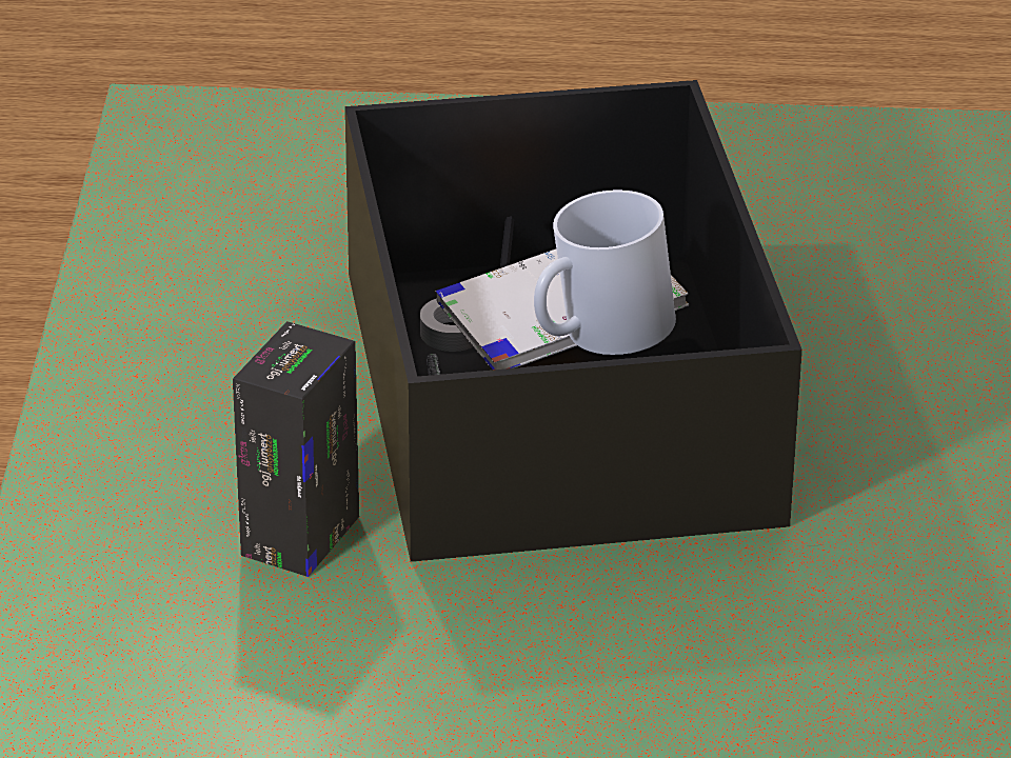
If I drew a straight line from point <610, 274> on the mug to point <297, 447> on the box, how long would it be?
Roughly 0.29 metres.
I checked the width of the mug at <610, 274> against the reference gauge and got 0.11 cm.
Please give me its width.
0.11 cm can't be right. It looks like about 0.11 metres.
